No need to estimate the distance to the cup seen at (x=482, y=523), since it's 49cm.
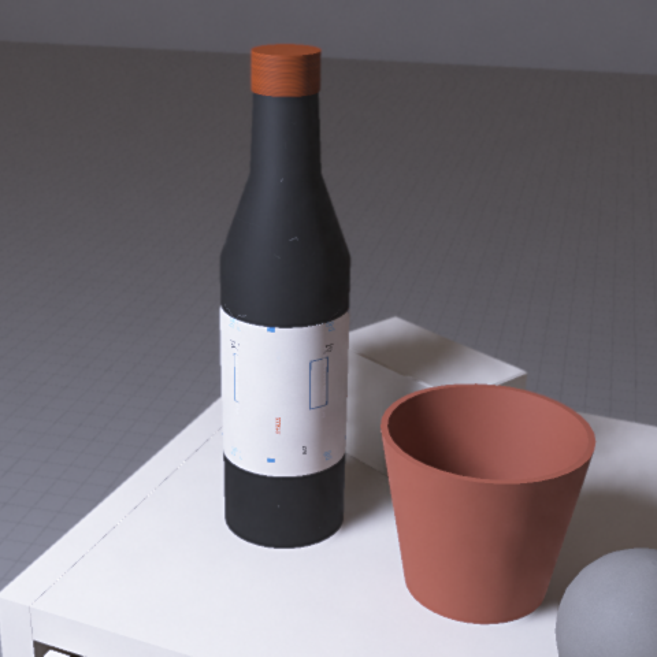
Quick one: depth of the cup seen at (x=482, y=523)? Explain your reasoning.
Depth = 49.0 cm (your figure)
So the depth is 49.0 cm.
